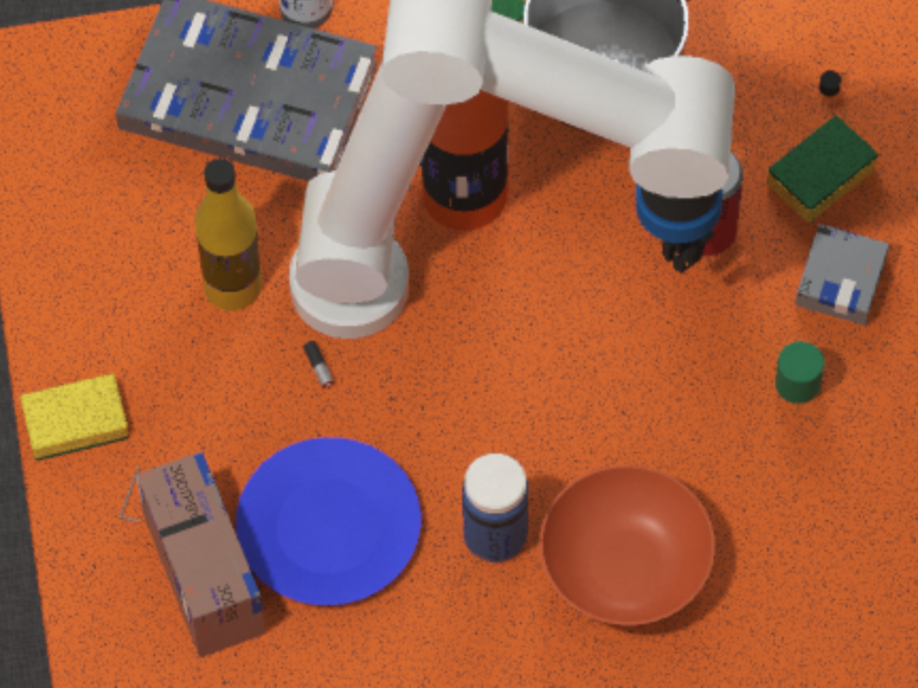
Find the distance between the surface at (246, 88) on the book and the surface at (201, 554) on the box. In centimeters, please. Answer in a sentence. My estimate is 56cm.
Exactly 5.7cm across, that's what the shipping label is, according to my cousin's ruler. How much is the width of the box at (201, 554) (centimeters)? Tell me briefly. 7cm or so.
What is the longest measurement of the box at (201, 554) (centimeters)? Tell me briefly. Around 18cm long.
